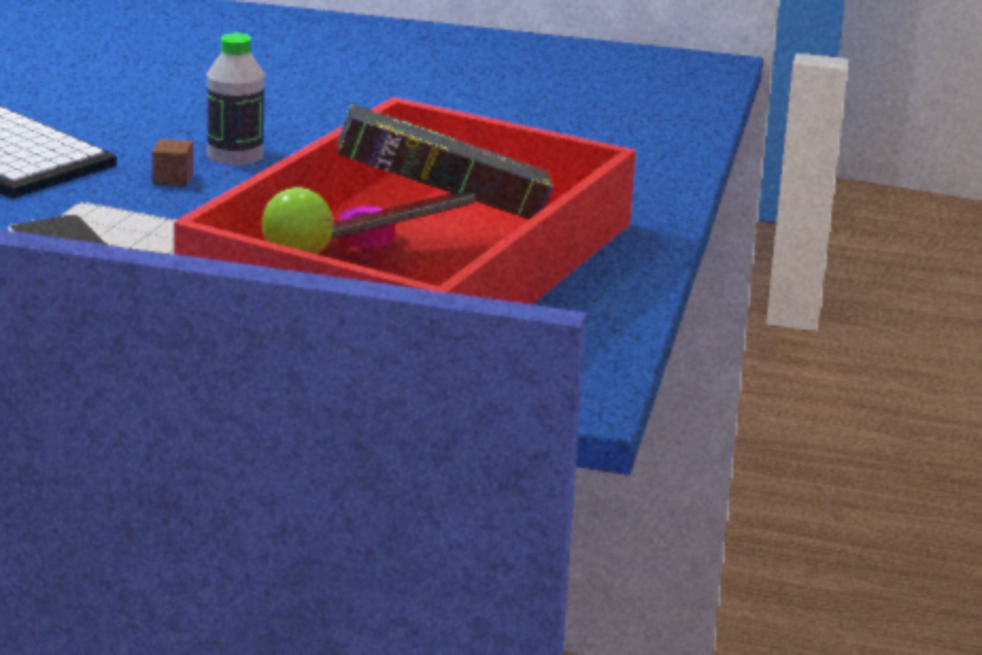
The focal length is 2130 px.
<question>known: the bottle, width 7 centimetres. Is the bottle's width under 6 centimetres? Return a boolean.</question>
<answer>false</answer>
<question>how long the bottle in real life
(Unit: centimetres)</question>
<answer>17</answer>
